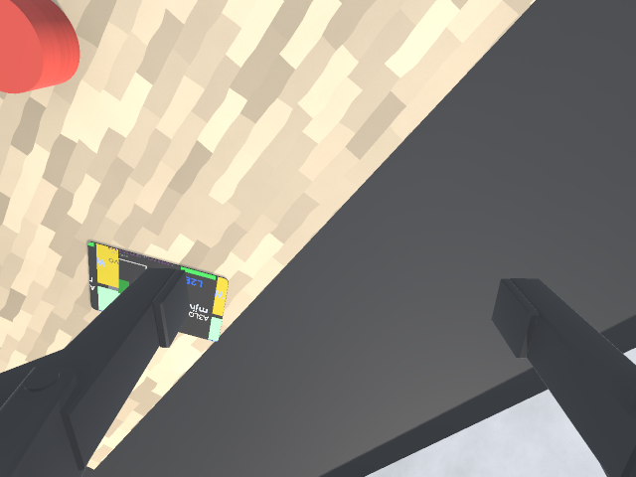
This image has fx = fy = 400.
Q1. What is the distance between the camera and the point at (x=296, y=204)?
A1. 208 mm

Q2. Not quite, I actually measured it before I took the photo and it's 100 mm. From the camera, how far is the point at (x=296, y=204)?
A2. 100 mm

